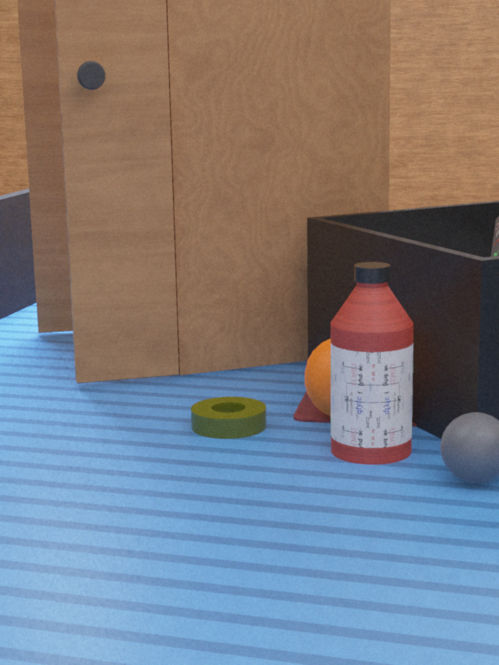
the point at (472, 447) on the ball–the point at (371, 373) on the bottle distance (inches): 4.2
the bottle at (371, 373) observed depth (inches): 38.1
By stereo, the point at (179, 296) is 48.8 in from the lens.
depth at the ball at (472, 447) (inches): 35.9
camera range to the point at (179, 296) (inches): 48.8
